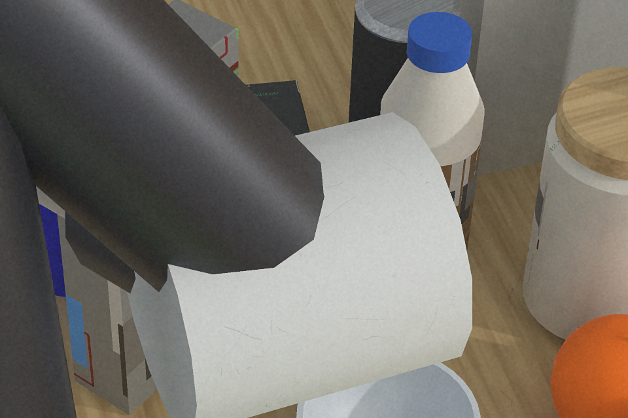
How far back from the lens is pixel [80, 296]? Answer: The depth at pixel [80, 296] is 81.1 centimeters.
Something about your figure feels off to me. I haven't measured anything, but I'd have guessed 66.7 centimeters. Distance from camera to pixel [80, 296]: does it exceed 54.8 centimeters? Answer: yes
